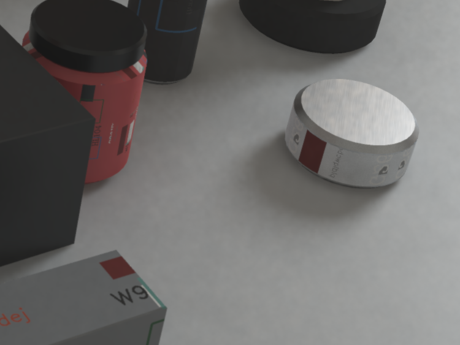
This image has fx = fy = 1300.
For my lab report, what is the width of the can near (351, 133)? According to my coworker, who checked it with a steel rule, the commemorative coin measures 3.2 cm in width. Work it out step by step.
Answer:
Depth ≈ 85.0 cm
Endpoints: (290, 115), (413, 152)
Span in the image = sqrt((413 - 290)^2 + (152 - 115)^2) = 128 px
Actual span = depth * span in the image / focal length = 85.0 * 128 / 1300 = 8.4 cm
